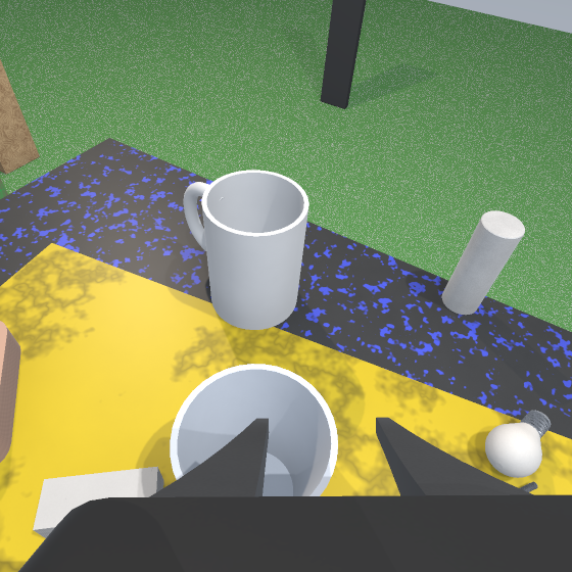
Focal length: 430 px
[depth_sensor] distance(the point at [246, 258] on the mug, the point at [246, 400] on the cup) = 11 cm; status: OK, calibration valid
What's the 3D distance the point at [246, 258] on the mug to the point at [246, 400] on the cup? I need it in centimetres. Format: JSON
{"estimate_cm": 11}
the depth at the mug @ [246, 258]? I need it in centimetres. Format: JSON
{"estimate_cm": 33.8}
